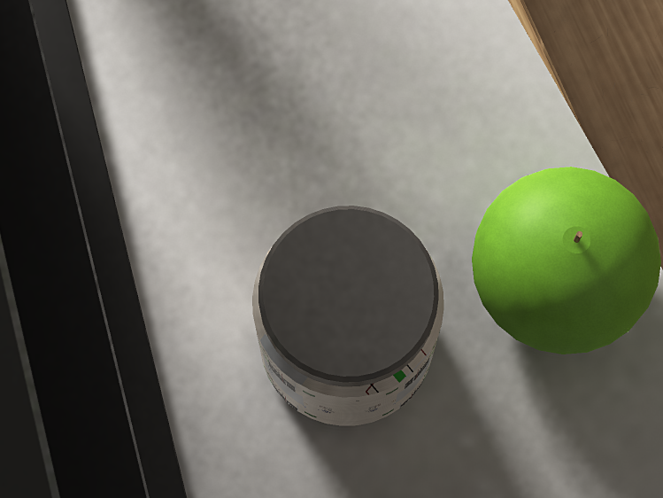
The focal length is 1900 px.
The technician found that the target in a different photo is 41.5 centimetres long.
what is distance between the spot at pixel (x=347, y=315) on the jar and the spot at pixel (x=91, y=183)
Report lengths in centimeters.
17
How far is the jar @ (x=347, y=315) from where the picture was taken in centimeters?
75.7
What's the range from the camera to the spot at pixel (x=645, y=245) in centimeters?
80.8
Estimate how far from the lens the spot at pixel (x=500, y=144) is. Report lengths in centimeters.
88.5
